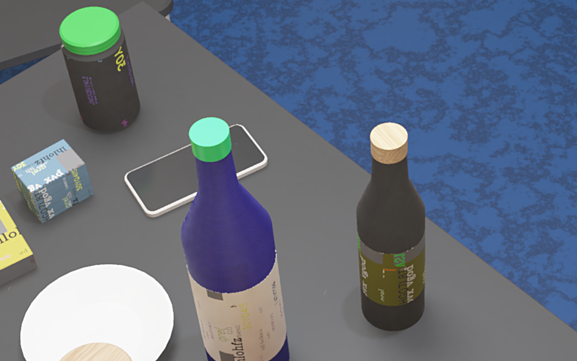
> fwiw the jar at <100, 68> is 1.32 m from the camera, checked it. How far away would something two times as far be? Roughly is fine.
2.64 m.
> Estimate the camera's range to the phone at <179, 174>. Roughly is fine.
1.33 m.
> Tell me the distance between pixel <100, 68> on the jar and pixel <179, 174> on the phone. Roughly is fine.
0.14 m.
